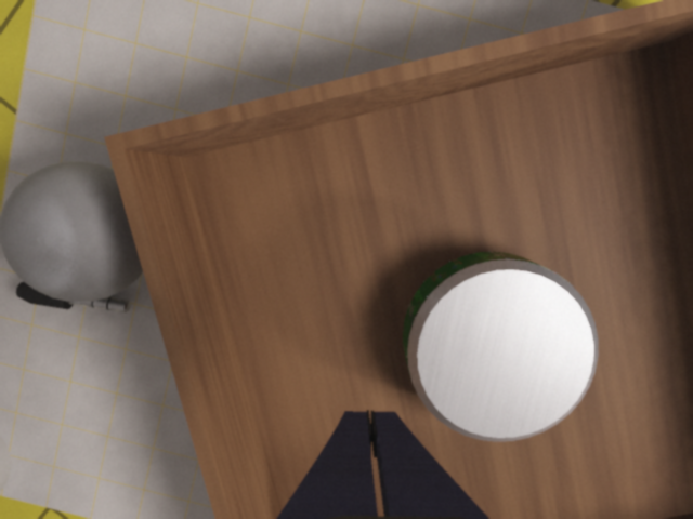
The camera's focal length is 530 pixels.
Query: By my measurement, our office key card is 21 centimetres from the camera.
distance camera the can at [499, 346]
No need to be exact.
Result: 23 centimetres
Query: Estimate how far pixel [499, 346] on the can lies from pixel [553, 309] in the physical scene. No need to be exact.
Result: 3 centimetres
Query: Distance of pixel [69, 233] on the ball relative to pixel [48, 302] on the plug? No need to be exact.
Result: 7 centimetres
